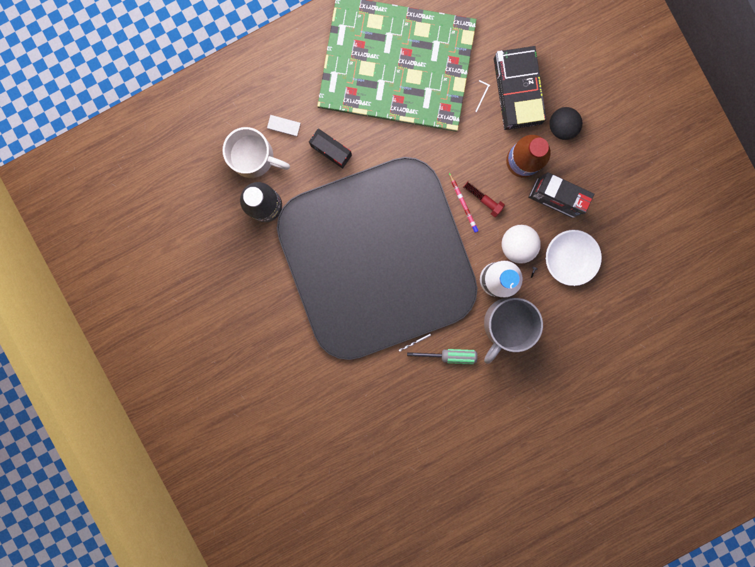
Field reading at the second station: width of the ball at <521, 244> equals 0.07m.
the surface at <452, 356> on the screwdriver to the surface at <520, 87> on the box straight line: 0.51m
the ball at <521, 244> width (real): 0.07m
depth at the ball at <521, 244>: 2.44m
